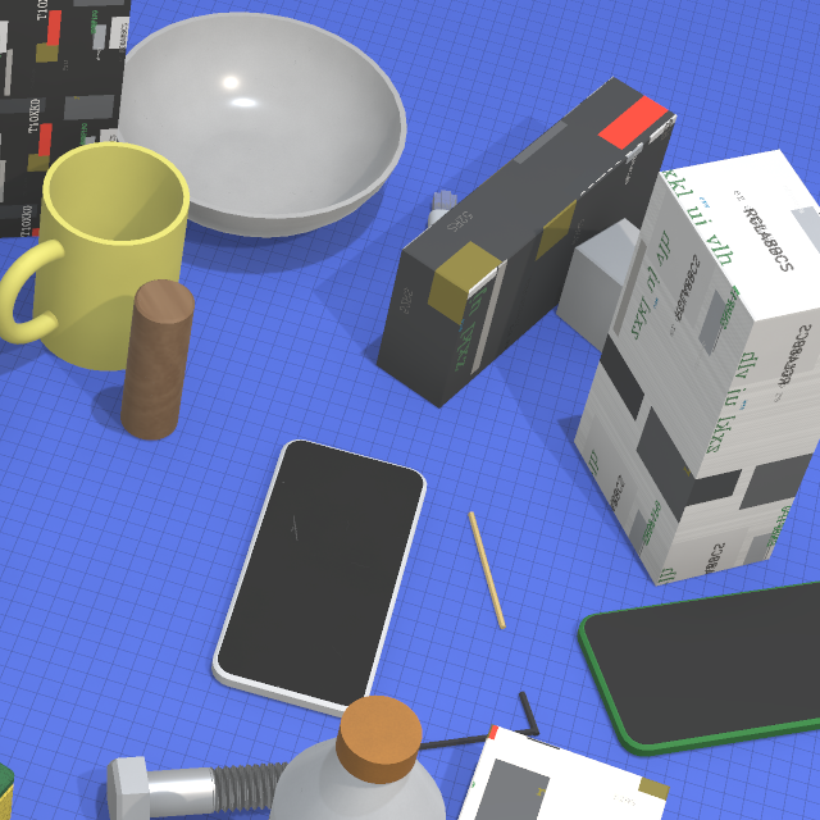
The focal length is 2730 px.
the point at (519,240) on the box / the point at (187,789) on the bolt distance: 32.4 centimetres
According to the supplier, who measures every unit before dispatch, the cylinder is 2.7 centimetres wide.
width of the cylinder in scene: 2.7 centimetres
